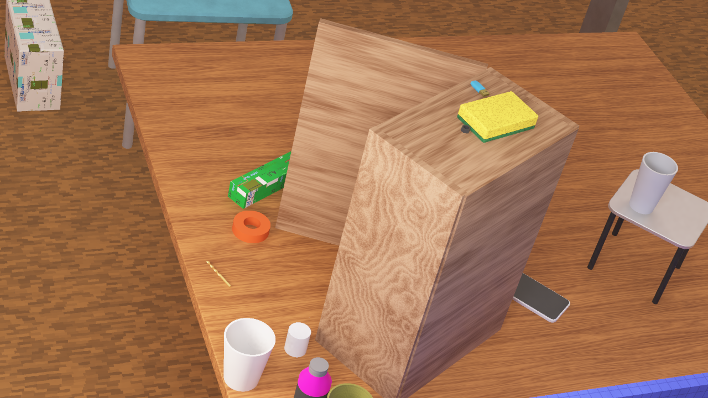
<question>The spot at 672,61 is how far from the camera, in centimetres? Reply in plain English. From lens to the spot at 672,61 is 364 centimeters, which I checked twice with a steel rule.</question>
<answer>Relative to the camera, the spot at 672,61 sits at a depth of 364 centimeters.</answer>
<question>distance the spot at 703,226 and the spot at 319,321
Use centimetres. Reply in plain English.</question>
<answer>A straight line from the spot at 703,226 to the spot at 319,321 would be 61 centimeters long.</answer>
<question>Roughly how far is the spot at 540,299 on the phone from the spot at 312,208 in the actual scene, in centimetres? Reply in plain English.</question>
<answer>Measured point to point, the spot at 540,299 on the phone and the spot at 312,208 are 36 centimeters apart.</answer>
